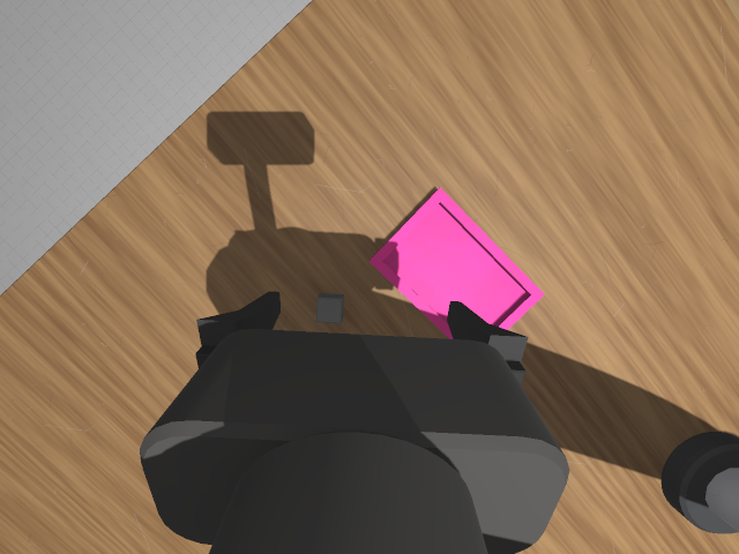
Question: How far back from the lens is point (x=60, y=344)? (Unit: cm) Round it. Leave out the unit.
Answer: 27

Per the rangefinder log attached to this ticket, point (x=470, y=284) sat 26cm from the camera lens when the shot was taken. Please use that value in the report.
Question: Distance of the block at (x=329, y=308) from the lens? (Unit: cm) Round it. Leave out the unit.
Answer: 24

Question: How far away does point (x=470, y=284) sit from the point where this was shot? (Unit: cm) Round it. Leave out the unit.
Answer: 26

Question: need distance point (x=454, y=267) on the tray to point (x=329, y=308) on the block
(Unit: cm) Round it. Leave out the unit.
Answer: 11

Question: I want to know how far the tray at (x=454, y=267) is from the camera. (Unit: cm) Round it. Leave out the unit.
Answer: 26

